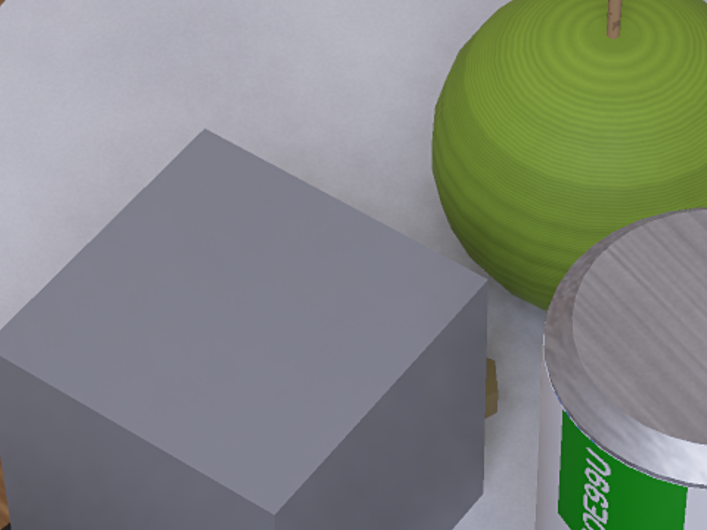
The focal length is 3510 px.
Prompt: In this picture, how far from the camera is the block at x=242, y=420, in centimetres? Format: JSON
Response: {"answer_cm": 59.2}

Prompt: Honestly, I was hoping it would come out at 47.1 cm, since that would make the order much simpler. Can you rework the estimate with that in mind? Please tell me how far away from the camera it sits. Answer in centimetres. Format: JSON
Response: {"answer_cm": 59.2}

